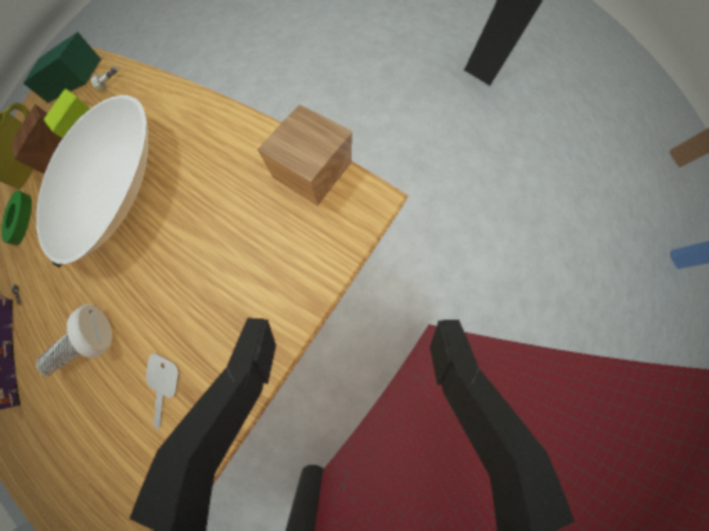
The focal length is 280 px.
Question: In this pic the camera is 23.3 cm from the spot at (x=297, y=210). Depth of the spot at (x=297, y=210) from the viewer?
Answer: 23.3 cm

